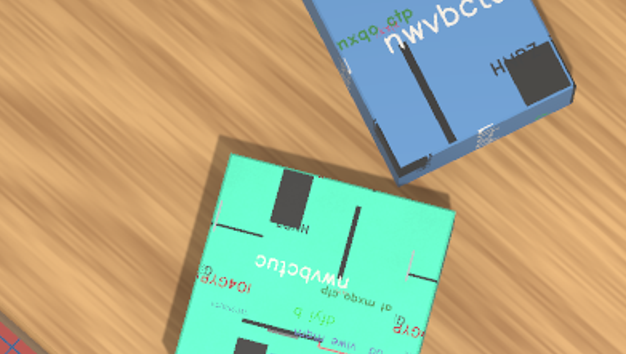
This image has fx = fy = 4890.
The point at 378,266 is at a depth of 5.6 feet.
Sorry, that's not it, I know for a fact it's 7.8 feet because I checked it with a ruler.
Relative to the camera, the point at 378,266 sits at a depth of 7.8 feet.
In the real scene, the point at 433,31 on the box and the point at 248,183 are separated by 0.4 feet, point to point.
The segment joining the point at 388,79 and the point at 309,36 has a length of 0.2 feet.
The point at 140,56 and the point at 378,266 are 0.6 feet apart.
